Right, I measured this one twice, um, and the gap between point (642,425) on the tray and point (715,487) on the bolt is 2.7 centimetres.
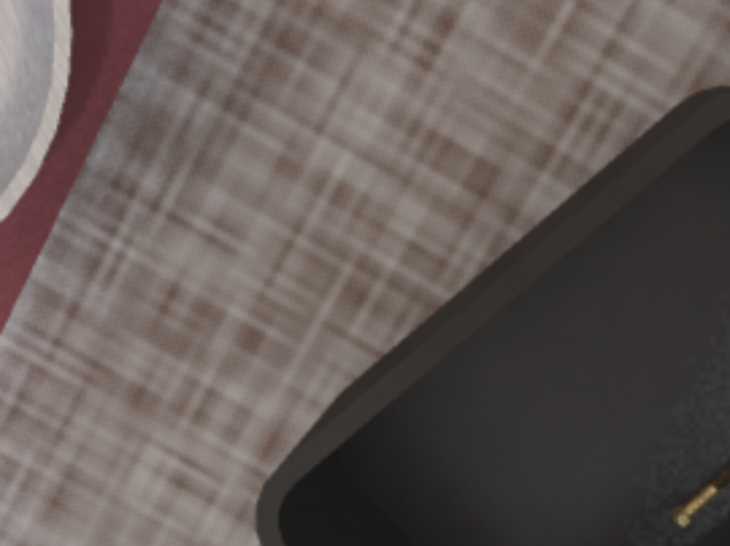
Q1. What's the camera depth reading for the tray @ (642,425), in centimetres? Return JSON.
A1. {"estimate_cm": 31}

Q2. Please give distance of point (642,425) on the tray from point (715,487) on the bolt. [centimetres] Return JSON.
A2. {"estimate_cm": 2.7}

